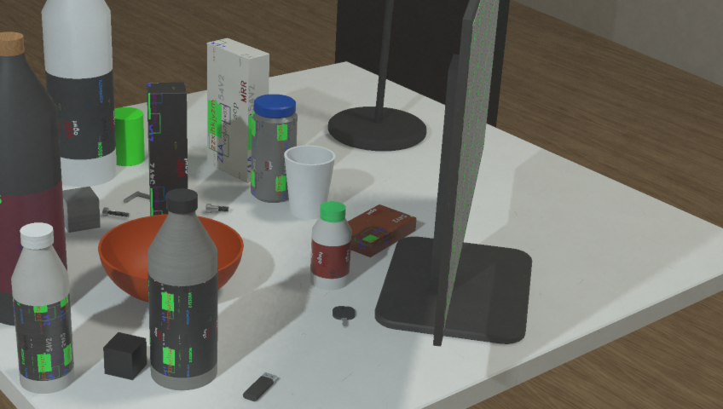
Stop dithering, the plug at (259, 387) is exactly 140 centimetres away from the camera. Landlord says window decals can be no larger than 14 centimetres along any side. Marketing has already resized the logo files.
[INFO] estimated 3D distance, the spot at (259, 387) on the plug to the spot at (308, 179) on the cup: 47.8 centimetres
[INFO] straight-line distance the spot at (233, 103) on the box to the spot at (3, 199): 55.8 centimetres
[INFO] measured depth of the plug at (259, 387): 140 centimetres
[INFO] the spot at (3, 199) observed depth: 143.6 centimetres
